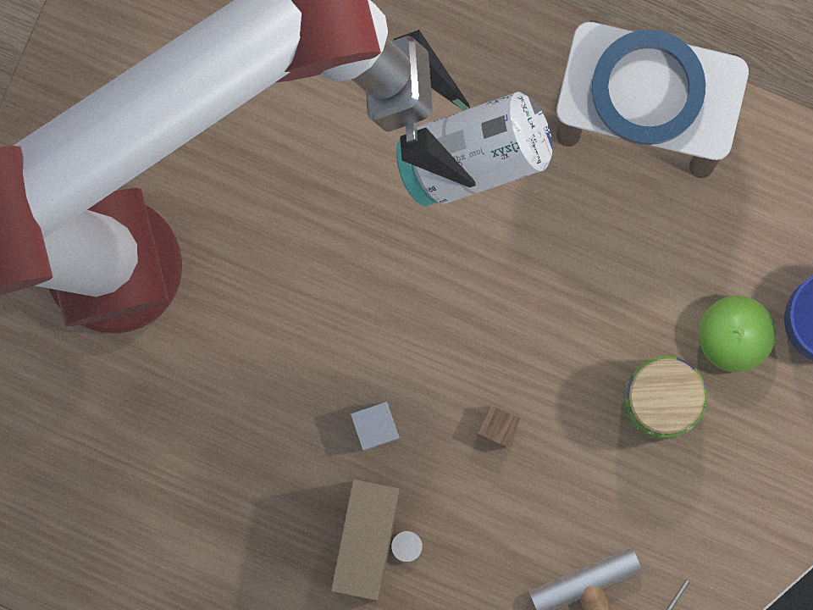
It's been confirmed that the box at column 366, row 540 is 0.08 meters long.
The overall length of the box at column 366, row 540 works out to 0.08 meters.
